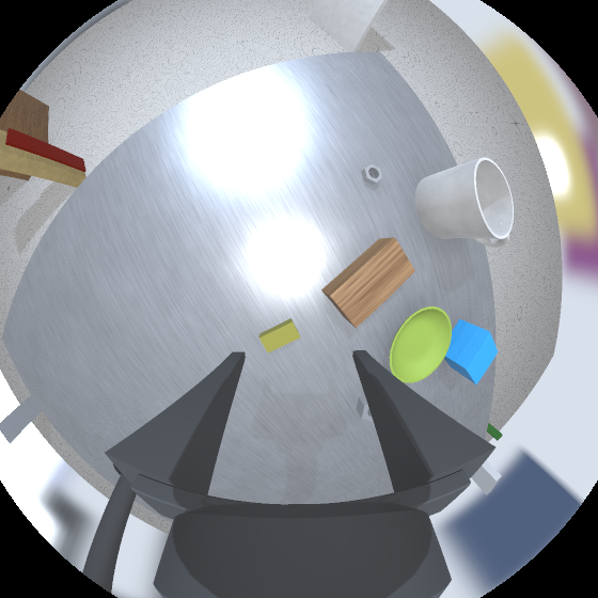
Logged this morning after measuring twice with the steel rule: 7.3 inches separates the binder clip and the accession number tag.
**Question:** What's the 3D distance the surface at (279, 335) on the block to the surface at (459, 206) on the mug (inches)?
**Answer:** 8.7 inches

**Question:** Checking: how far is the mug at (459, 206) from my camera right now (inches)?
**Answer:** 6.1 inches

